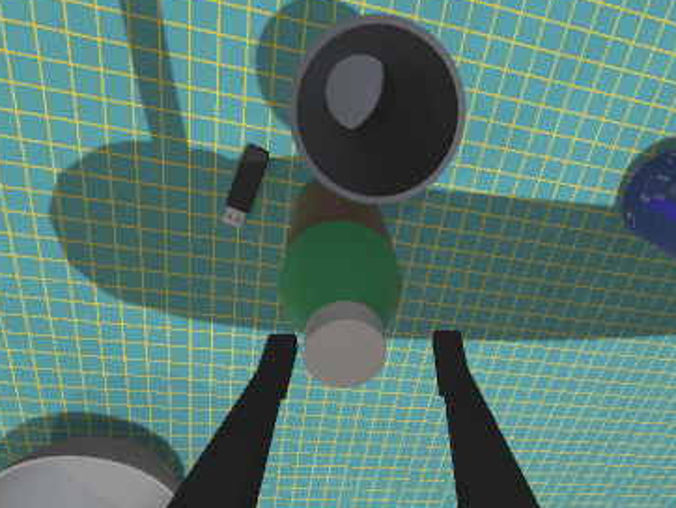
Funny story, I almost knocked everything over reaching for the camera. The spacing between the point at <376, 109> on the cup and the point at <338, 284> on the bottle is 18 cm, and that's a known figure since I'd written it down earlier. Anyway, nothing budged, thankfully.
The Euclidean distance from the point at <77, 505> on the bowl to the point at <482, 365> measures 45.5 cm.
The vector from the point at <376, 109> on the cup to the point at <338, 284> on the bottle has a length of 18 cm.
